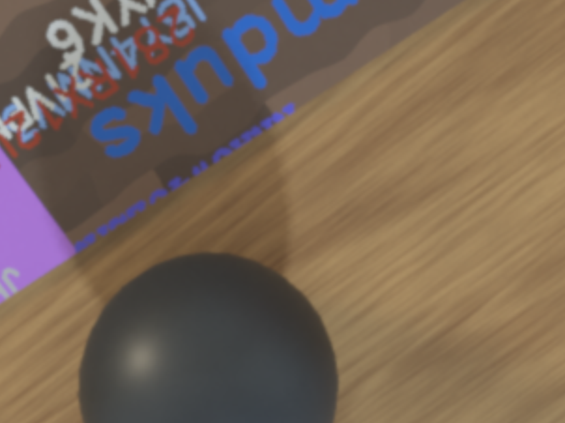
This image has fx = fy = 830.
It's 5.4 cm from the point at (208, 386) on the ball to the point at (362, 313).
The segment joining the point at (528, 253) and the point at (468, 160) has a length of 2.4 cm.
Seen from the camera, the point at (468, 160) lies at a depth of 16.6 cm.
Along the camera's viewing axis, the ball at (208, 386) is 12.7 cm out.
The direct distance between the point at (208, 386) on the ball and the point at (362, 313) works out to 5.4 cm.
